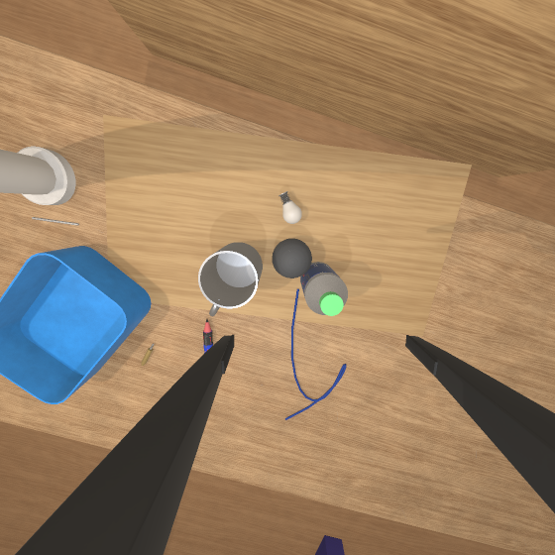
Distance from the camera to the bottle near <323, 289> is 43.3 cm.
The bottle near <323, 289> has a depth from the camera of 43.3 cm.
